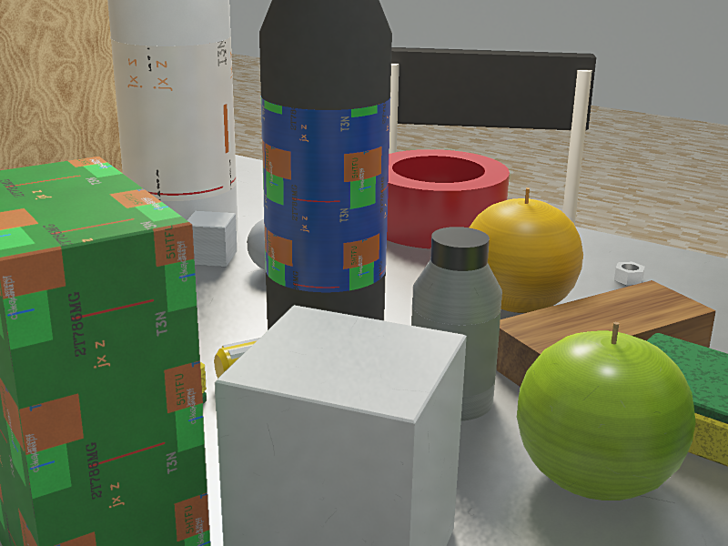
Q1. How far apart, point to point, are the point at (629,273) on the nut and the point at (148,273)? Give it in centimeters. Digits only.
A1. 44.6

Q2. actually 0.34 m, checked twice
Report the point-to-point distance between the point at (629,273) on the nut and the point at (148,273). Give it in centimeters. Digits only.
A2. 34

